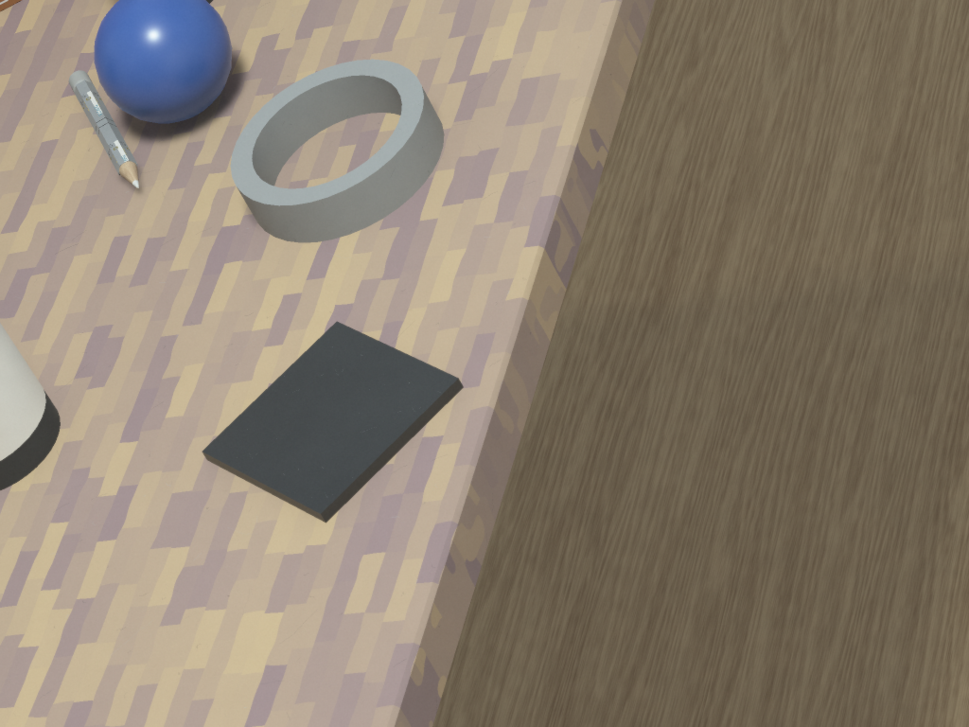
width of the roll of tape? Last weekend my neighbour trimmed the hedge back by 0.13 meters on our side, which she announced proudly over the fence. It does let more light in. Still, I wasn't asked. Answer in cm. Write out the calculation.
Distance from the camera ~ 186.6 cm
Opposite edges: (245, 201), (429, 101)
Size in pixels = sqrt((429 - 245)**2 + (201 - 101)**2) = 209 px
Focal length ~ 4060 px
Real size = distance from the camera * size in pixels / focal length = 186.6 * 209 / 4060 = 9.6 cm
